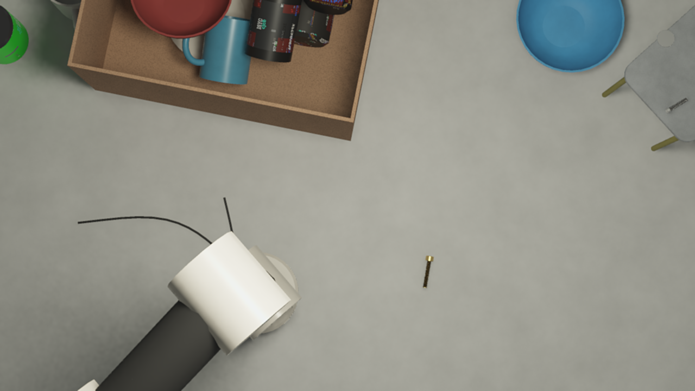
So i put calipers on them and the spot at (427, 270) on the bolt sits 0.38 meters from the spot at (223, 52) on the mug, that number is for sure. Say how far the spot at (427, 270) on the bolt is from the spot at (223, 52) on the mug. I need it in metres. The answer is 0.38 meters.
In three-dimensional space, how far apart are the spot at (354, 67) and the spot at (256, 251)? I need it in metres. Straight line: 0.29 meters.
